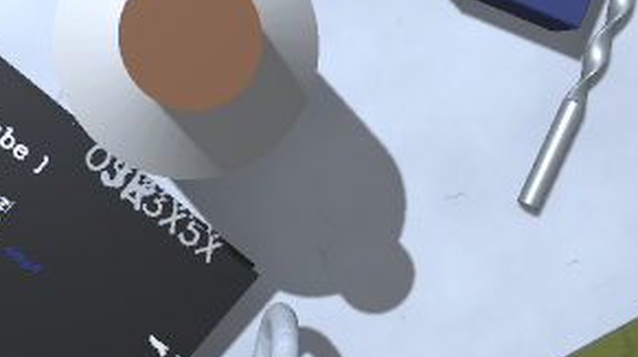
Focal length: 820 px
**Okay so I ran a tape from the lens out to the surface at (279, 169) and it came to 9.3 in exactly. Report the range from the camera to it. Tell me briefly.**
Depth: 9.3 in.

